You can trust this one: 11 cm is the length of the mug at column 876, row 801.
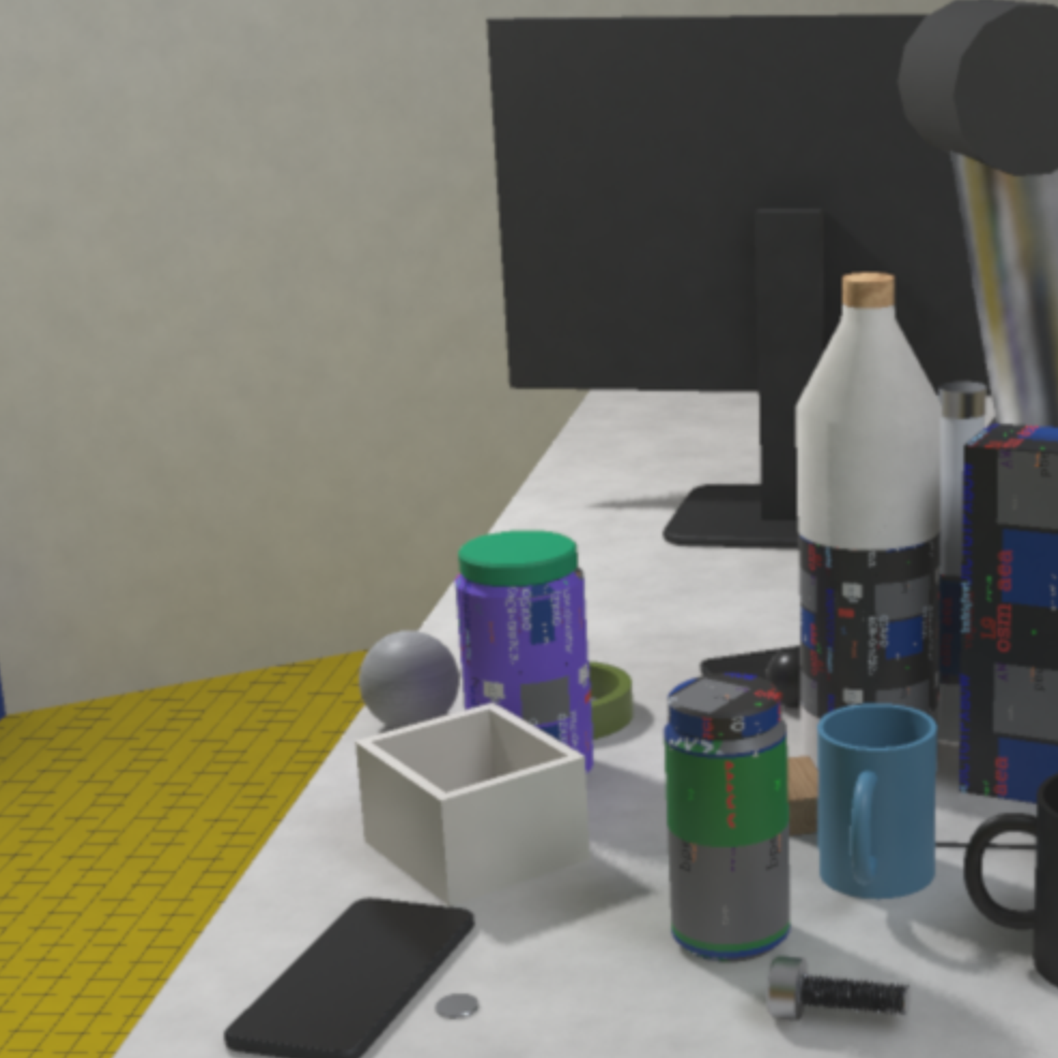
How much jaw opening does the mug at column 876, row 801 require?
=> About 6.3 cm.
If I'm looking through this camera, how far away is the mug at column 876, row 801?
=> About 106.9 cm.
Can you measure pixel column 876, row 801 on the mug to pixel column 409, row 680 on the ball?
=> About 37.2 cm.
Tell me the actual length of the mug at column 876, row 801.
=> 11 cm.
